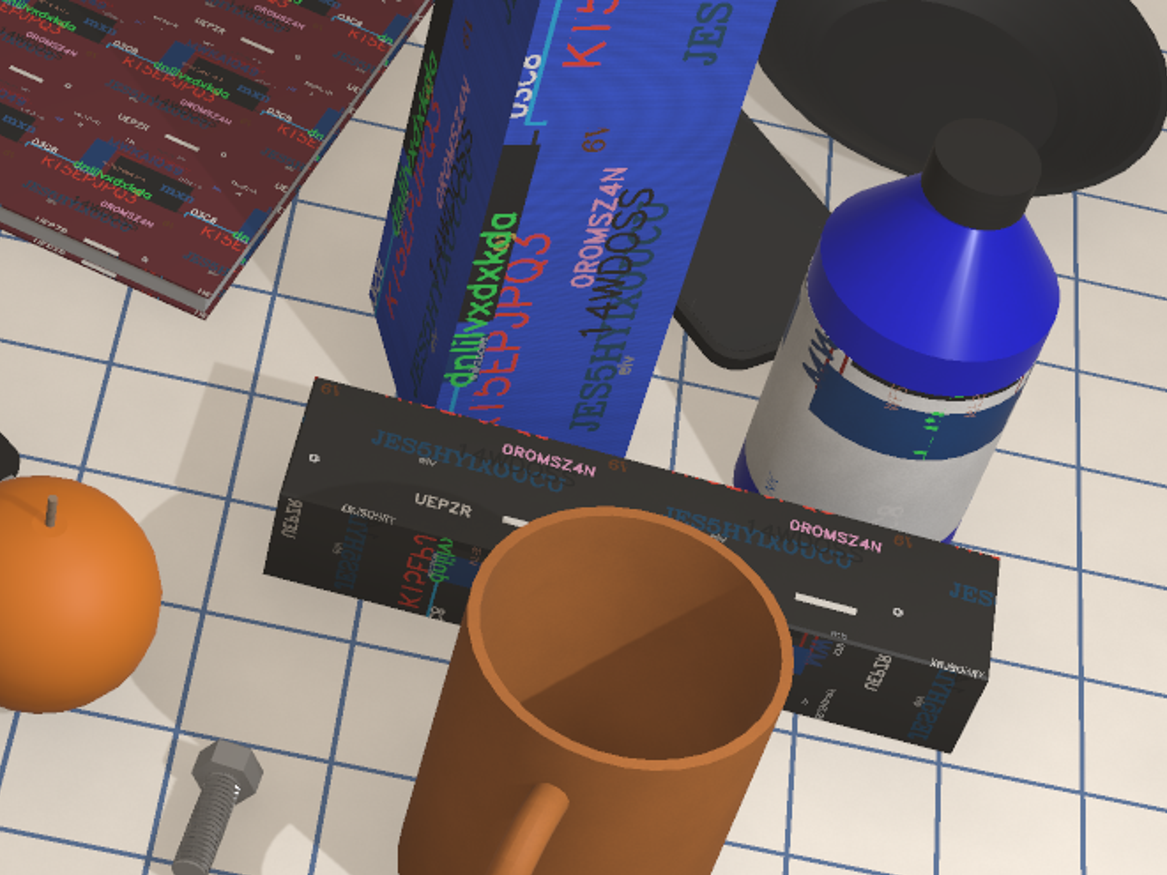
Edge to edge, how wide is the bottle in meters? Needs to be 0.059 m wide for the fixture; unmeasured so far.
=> roughly 0.068 m
